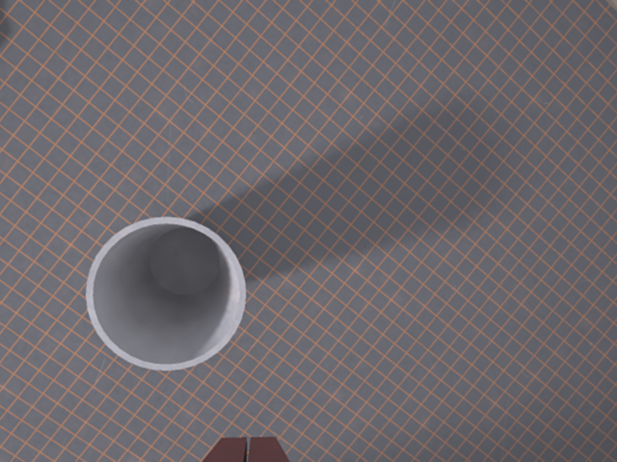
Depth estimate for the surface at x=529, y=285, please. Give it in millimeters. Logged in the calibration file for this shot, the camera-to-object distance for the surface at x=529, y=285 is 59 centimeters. 590 mm
